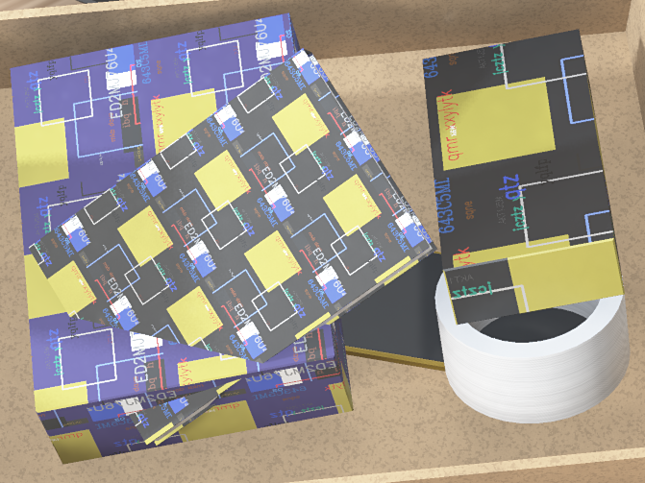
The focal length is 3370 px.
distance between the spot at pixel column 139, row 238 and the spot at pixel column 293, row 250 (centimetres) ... 8
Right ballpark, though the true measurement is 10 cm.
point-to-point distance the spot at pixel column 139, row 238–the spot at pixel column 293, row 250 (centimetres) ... 10
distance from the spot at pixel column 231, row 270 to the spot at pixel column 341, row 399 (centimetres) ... 11
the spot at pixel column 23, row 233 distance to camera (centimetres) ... 211
